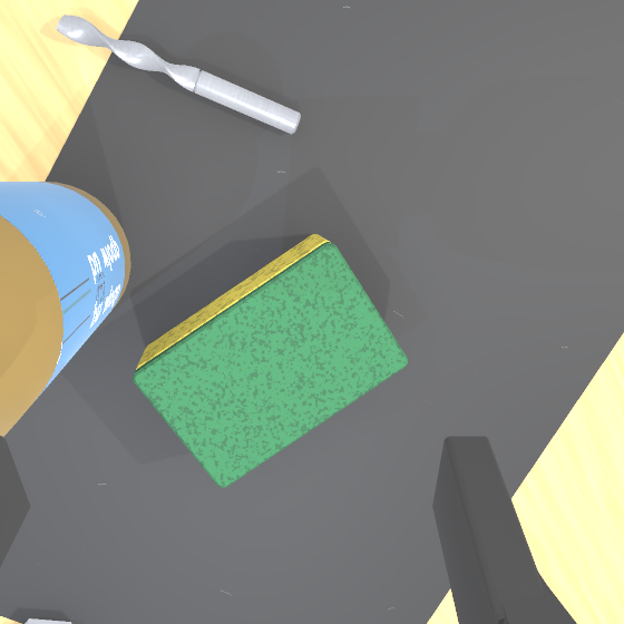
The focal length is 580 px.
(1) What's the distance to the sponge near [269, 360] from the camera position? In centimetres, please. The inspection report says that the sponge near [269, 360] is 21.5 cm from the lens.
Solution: 21.5 cm
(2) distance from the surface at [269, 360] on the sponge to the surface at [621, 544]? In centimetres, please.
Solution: 23 cm
